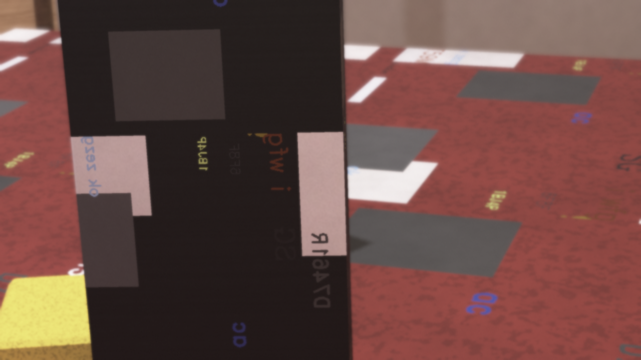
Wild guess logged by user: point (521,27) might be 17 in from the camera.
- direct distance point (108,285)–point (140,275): 0.4 in
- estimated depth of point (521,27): 168.9 in
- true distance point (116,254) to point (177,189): 1.2 in
